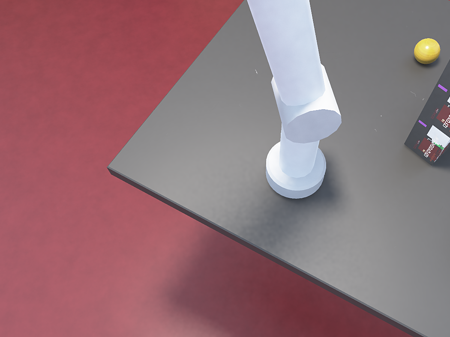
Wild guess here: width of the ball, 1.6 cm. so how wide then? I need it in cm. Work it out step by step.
Distance ≈ 76.2 cm
Edge pixels: (414, 51), (439, 51)
Apparent size = 439 - 414 = 25 px
Focal length ≈ 450 px
Actual size = distance · apparent size / focal length = 76.2 · 25 / 450 = 4.2 cm
